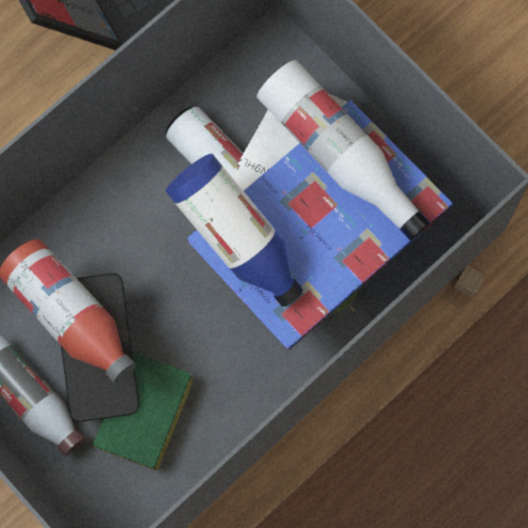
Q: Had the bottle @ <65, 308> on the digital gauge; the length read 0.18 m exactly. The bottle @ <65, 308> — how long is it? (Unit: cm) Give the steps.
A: Real span = 18.0 cm, as given
Answer: 18.0 cm
